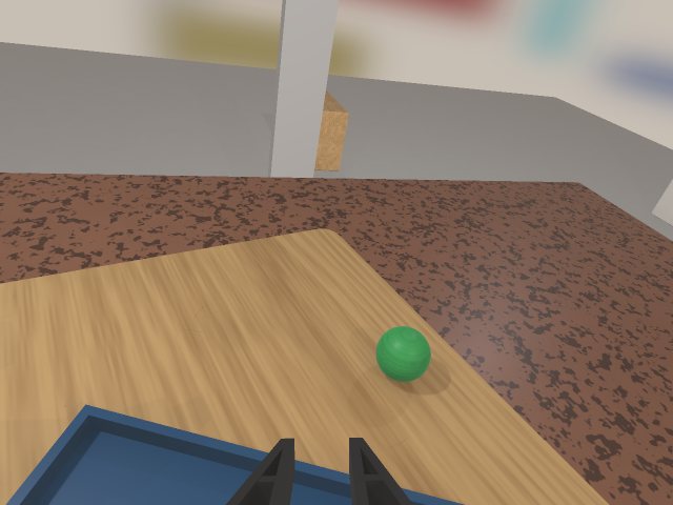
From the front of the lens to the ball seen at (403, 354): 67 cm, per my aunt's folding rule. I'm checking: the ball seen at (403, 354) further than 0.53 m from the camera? yes
